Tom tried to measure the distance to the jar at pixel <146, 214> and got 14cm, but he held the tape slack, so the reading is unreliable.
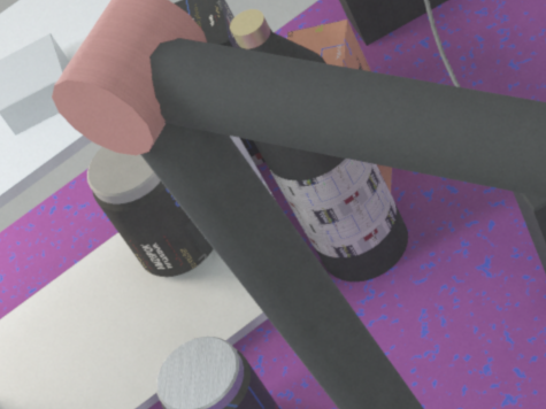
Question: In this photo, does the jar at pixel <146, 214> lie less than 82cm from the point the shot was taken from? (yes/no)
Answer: no

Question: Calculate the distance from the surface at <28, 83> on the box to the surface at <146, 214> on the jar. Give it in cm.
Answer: 24cm

